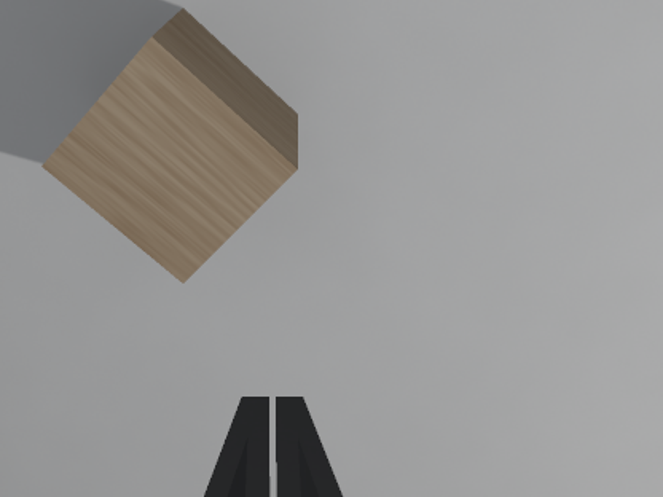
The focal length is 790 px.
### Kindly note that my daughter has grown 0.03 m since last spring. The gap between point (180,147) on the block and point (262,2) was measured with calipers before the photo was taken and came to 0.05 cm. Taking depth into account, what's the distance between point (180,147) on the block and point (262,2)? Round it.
About 0.05 m, going by the photo. Is 0.05 cm a typo?

